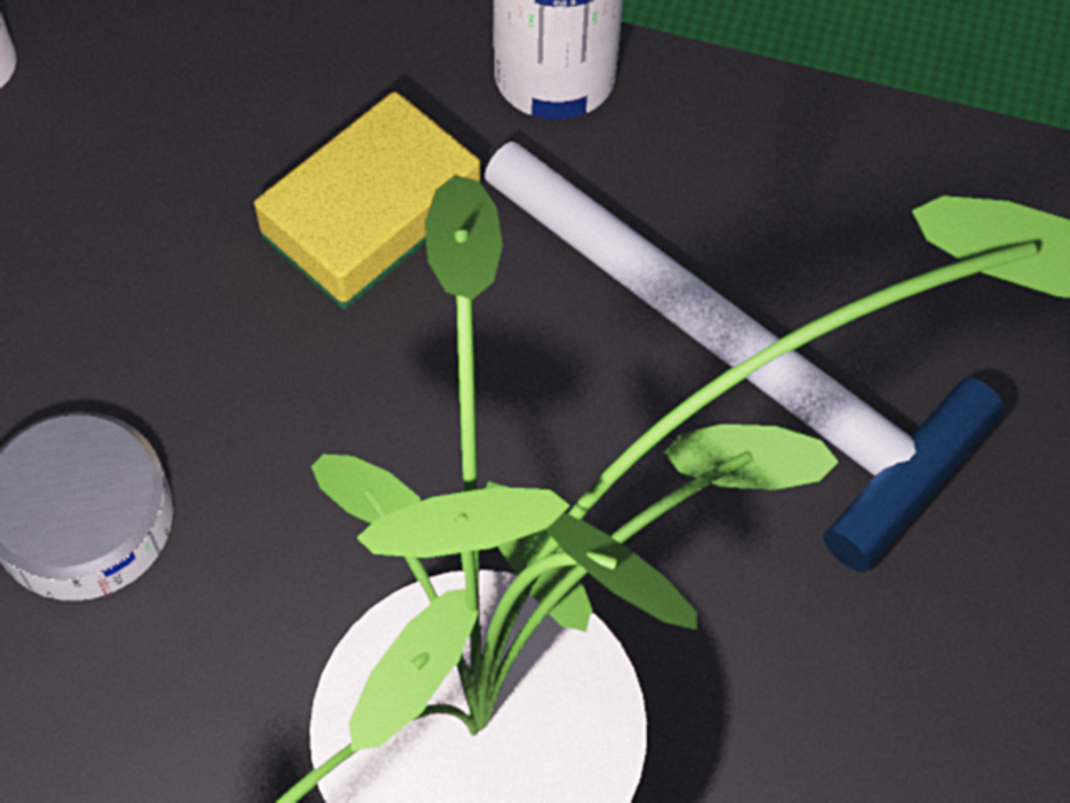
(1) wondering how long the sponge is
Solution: 0.103 m.
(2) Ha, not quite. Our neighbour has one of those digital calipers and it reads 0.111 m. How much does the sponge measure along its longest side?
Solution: 0.111 m.
